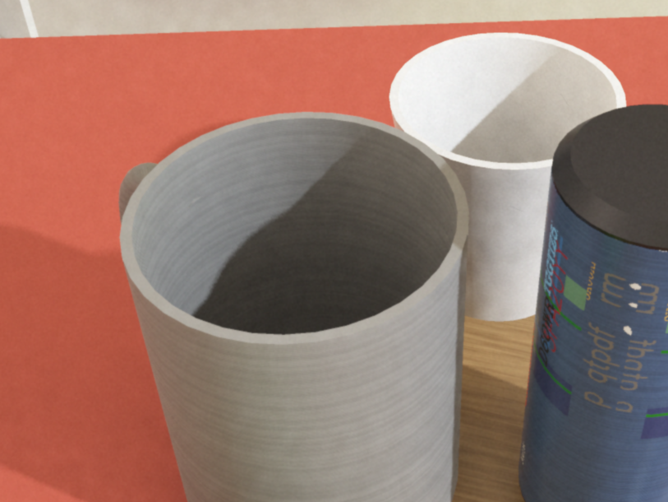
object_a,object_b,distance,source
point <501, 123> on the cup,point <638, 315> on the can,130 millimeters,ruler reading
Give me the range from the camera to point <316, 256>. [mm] 262 millimeters
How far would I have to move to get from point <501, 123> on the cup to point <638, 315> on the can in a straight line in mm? 130 millimeters
